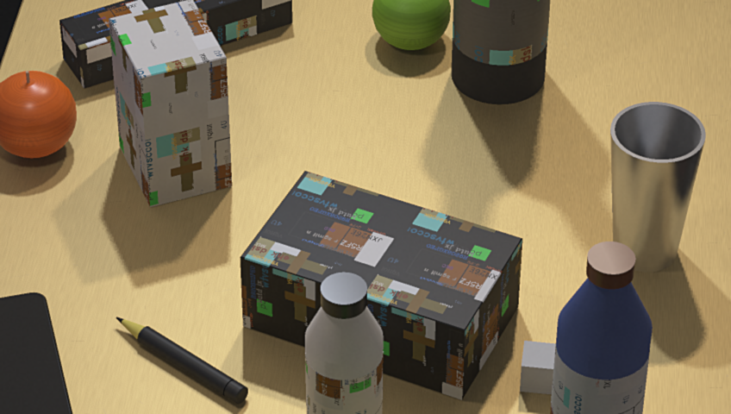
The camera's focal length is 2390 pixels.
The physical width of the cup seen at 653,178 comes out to 0.06m.
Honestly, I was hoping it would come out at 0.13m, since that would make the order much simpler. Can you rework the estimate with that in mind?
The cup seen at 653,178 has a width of 0.06m.
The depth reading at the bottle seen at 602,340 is 1.5m.
